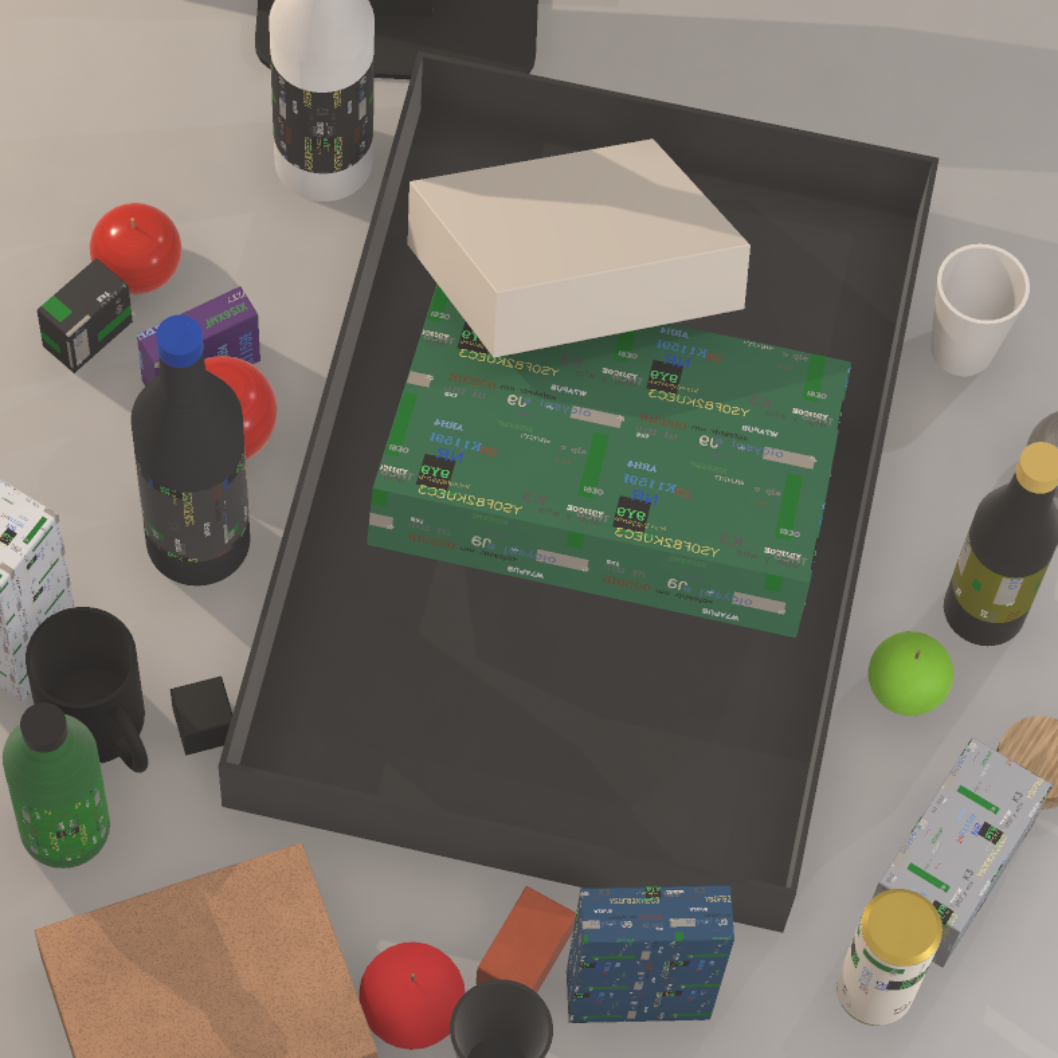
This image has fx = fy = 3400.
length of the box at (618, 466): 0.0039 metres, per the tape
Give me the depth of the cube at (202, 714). About 2.37 metres.
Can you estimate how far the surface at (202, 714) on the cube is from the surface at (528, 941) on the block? About 0.28 metres.
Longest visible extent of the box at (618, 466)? 0.0039 metres can't be right. It looks like about 0.31 metres.
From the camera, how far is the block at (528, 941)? About 2.3 metres.
